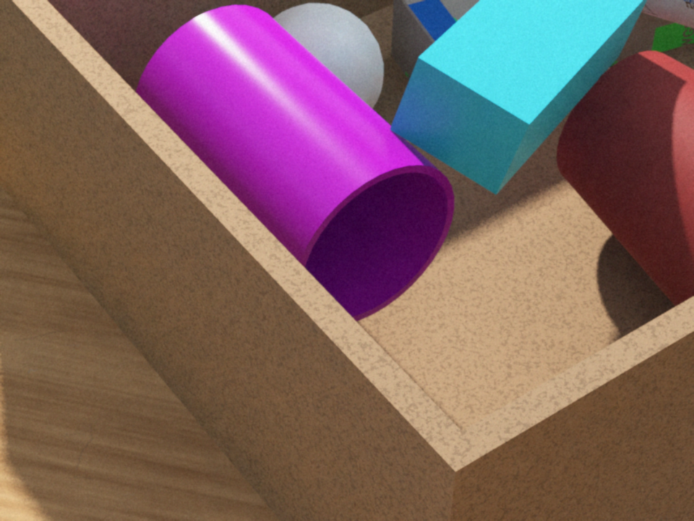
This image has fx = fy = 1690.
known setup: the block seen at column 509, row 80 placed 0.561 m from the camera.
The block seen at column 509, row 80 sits 0.561 m from the camera.
